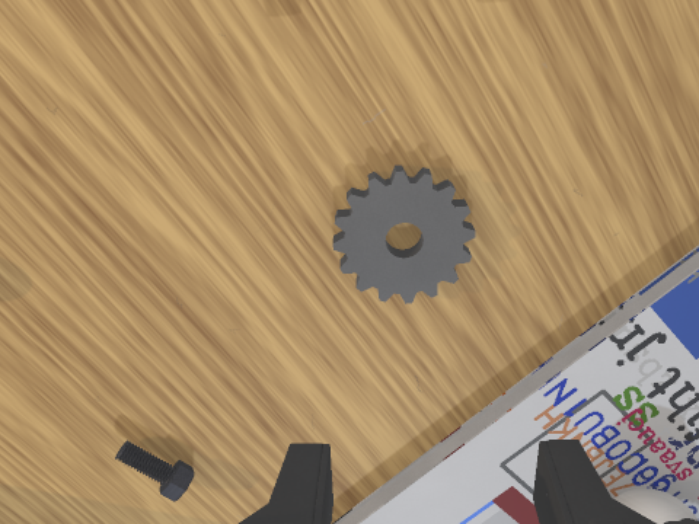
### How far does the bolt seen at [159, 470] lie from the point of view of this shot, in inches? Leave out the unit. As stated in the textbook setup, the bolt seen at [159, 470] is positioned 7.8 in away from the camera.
7.8

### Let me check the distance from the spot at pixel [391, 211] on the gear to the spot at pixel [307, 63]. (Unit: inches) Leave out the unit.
1.6

